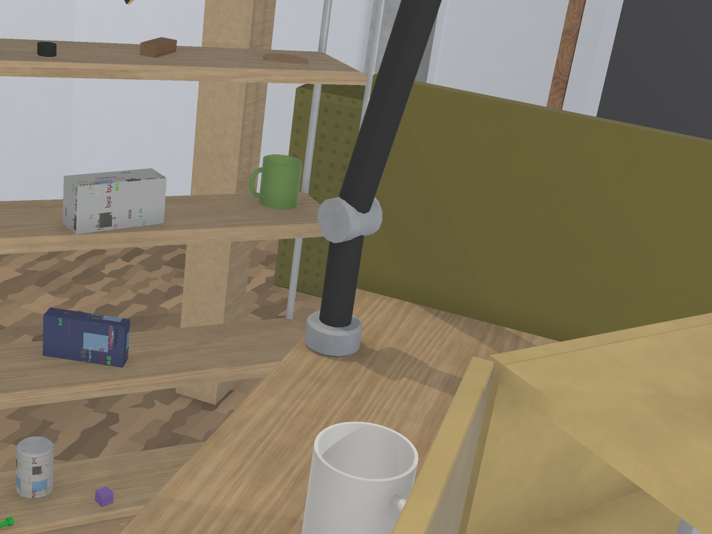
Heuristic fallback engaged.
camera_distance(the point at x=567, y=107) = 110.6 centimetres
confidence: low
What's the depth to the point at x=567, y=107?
419.1 centimetres.
